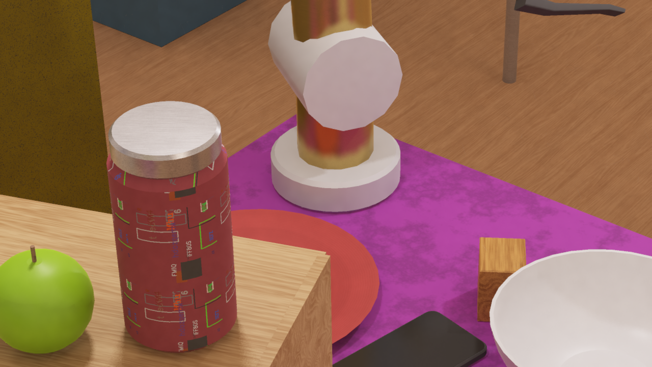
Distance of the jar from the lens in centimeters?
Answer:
82.2 centimetres
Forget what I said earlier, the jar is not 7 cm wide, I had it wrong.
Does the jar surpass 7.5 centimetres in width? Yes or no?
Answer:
No
